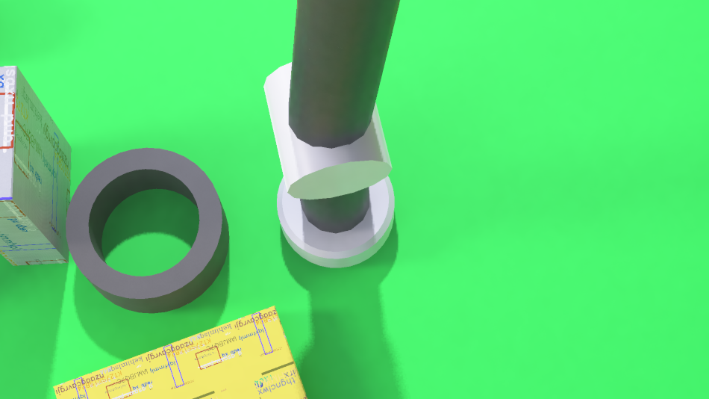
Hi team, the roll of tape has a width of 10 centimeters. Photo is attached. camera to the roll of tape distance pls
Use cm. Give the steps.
True size ≈ 10.0 cm (your figure)
Endpoints: (78, 265), (217, 196)
Size in pixels = sqrt((217 - 78)^2 + (265 - 196)^2) = 155 px
Focal length ≈ 1400 px
Depth = focal length * true size / size in pixels = 1400 * 10.0 / 155 = 90.3 cm
